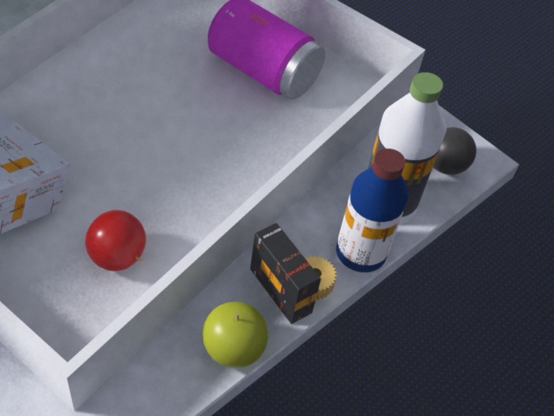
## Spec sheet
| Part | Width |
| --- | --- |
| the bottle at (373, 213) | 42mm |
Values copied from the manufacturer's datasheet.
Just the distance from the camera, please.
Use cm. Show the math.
Physical size ≈ 4.2 cm (from the question)
Opposite edges: (348, 201), (400, 218)
Size in pixels = √((400 - 348)² + (218 - 201)²) = 55 px
Focal length ≈ 860 px
Distance from the camera = focal length · physical size / size in pixels = 860 · 4.2 / 55 = 65.7 cm
